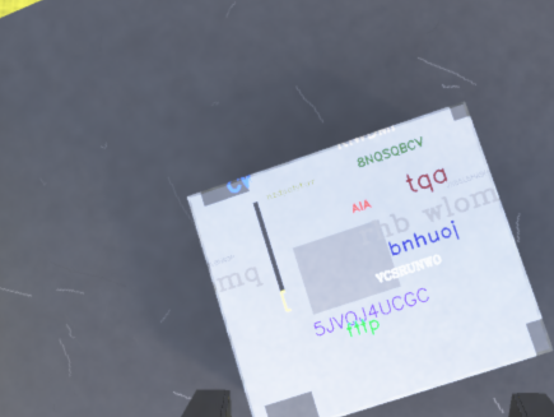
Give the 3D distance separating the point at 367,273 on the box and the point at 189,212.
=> Looks like 7.2cm.
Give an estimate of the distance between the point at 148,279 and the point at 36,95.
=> Roughly 7.1cm.
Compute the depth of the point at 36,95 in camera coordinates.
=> Around 23cm.
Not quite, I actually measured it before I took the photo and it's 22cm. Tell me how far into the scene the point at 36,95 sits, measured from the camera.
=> The depth is 22cm.
